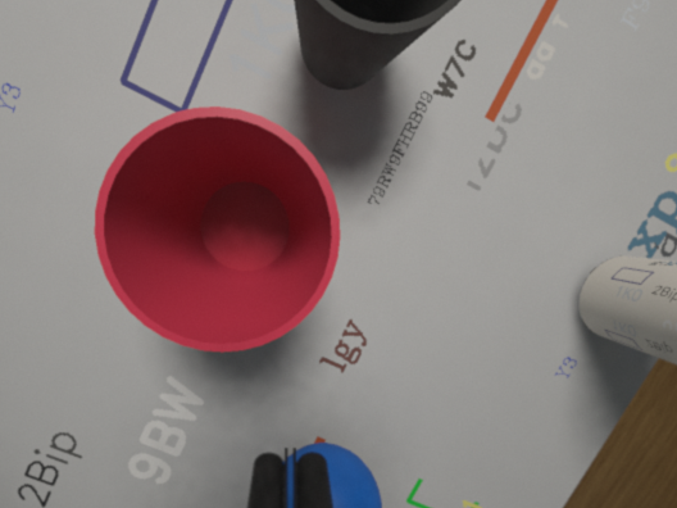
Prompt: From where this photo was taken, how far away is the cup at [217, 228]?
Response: approx. 221 millimetres

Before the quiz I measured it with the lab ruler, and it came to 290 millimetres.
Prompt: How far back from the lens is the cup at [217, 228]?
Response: 290 millimetres

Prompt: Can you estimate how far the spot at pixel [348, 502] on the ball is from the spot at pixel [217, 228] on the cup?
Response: approx. 214 millimetres

